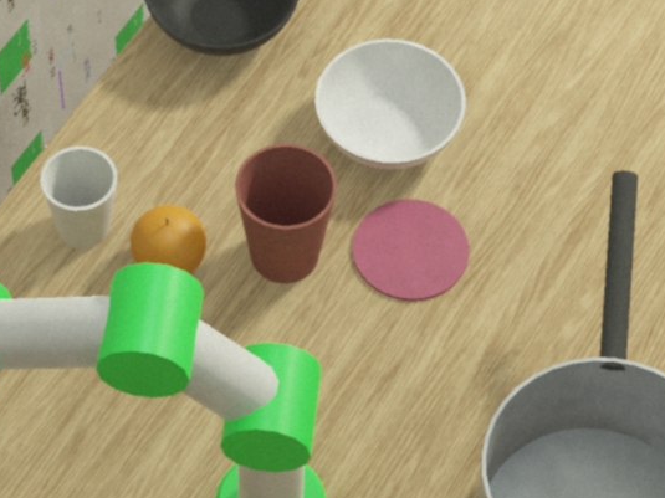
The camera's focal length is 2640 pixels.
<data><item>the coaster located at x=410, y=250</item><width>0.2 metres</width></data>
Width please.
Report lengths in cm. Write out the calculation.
Physical span = 20.0 cm (your figure)
Answer: 20.0 cm
